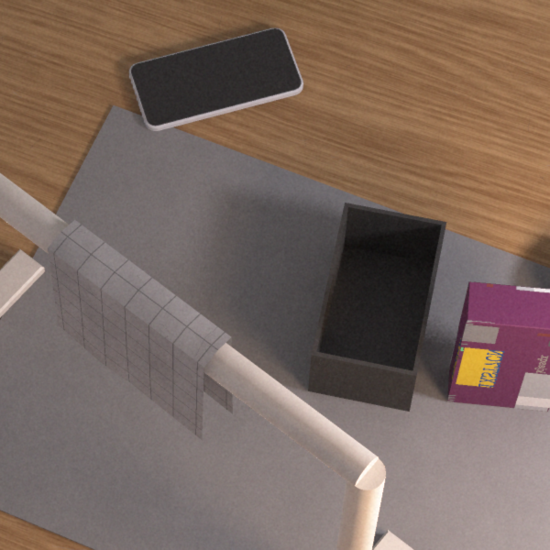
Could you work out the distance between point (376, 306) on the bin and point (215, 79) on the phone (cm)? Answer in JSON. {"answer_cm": 28}
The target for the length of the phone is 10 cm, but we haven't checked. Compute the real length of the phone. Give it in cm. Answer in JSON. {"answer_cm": 16}
